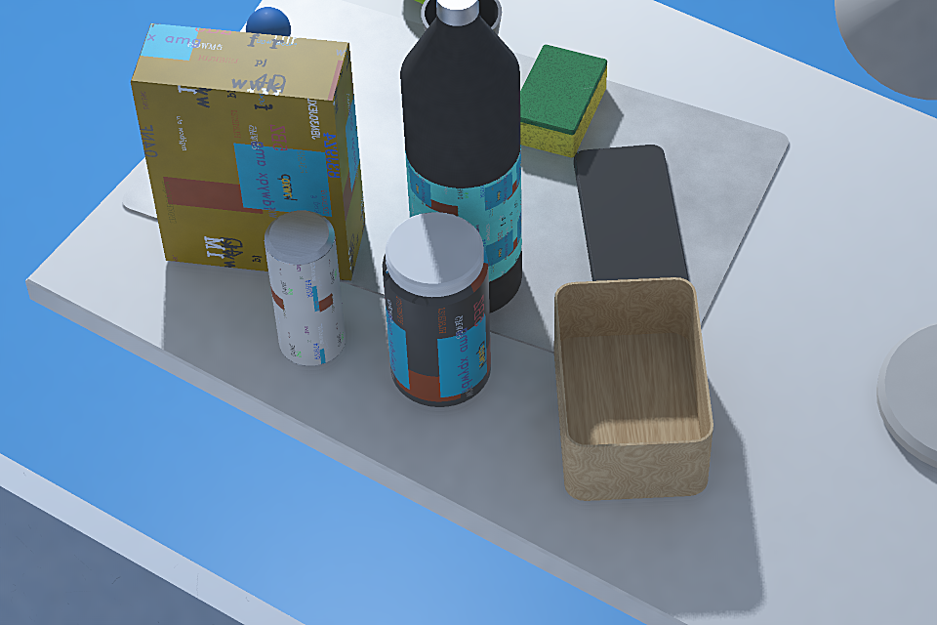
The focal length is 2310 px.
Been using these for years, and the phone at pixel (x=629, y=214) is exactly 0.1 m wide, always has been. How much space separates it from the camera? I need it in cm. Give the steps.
Physical span ≈ 10.0 cm (given)
Edges: (583, 223), (674, 209)
Apparent span = sqrt((674 - 583)^2 + (223 - 209)^2) = 92 px
Distance from the camera = focal length * physical span / apparent span = 2310 * 10.0 / 92 = 251.1 cm
